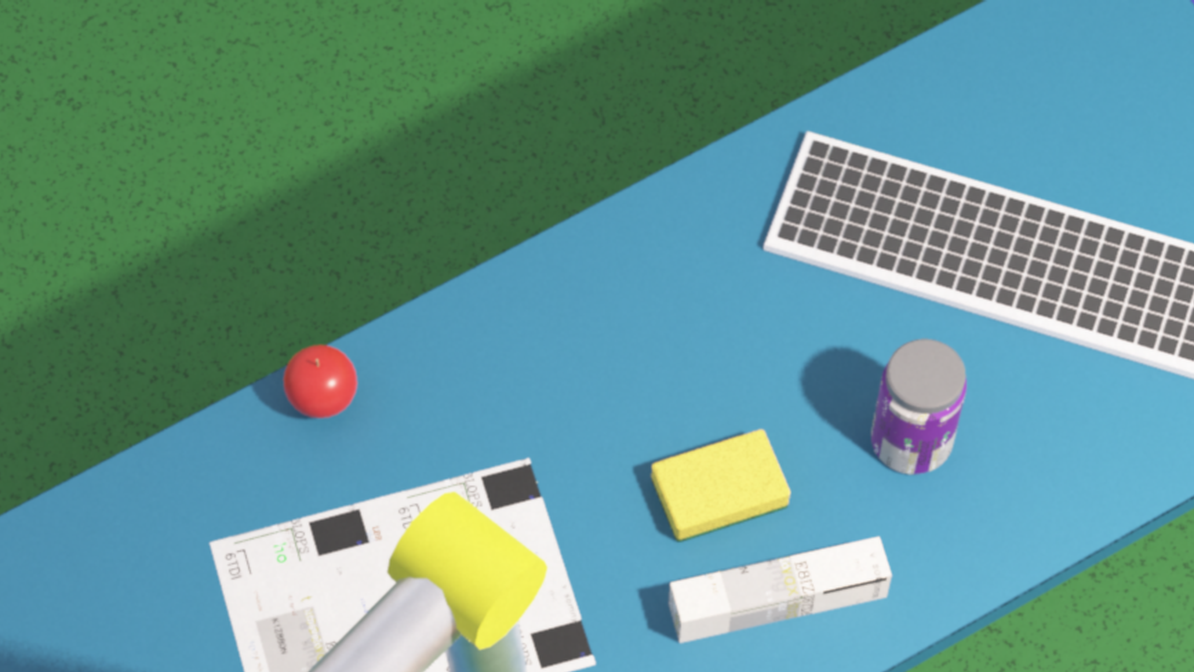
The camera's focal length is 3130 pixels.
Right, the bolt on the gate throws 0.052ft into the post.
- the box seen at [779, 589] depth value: 8.9ft
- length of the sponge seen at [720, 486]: 0.4ft
